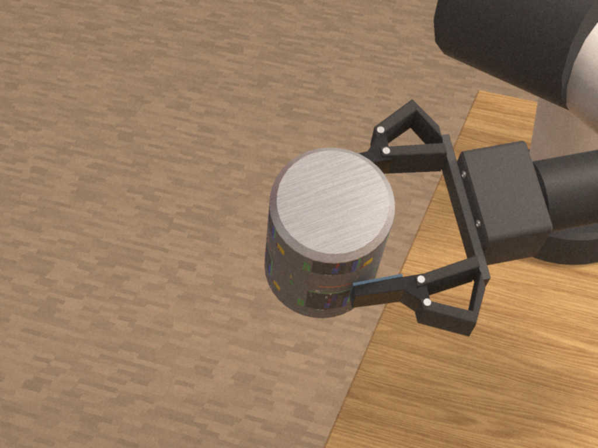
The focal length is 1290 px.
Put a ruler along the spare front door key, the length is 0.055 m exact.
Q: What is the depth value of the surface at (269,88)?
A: Roughly 2.759 m.
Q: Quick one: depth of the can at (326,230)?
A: Depth: 0.748 m.
